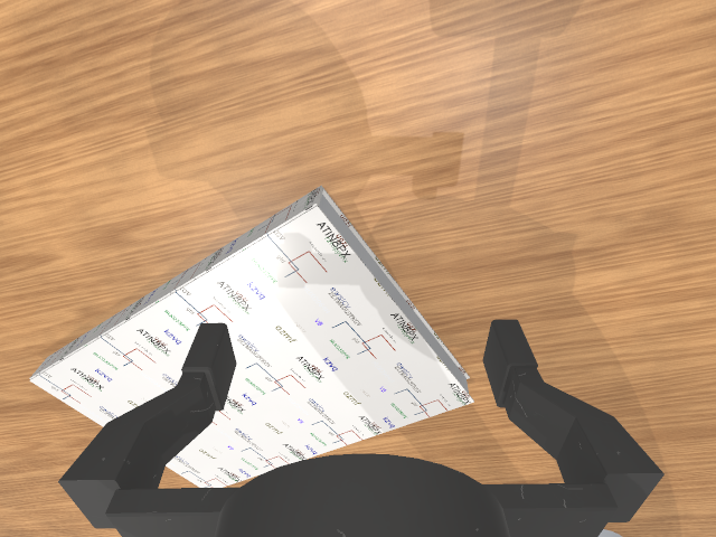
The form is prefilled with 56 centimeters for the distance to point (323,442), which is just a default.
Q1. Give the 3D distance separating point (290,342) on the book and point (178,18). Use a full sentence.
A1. Taking depth into account, point (290,342) on the book and point (178,18) are 16.4 centimeters apart.

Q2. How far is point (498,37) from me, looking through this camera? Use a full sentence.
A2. The range from the camera to point (498,37) is 17 centimeters.

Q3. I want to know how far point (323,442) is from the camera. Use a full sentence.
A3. The distance from the camera to point (323,442) is 30.5 centimeters.

